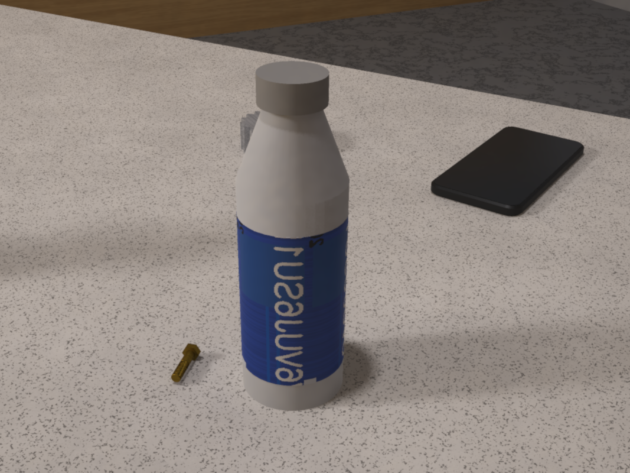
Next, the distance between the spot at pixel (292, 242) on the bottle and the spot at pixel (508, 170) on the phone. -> around 31.2 cm
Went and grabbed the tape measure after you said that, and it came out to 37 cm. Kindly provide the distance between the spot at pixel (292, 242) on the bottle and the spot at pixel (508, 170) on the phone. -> 37 cm
